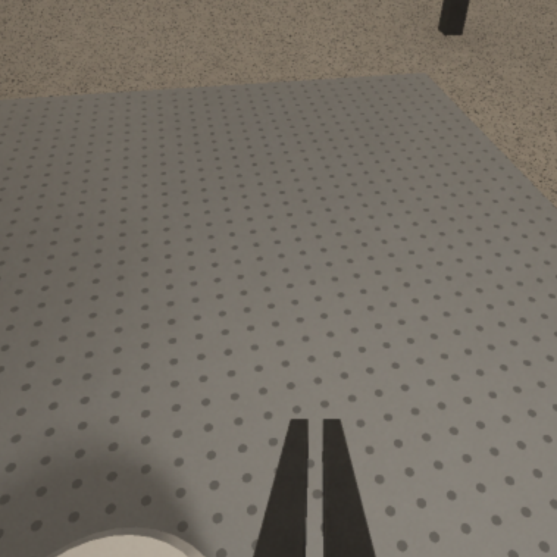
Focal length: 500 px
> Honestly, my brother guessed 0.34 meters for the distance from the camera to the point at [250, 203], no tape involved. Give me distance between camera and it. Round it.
0.38 meters
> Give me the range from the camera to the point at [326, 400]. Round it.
0.26 meters
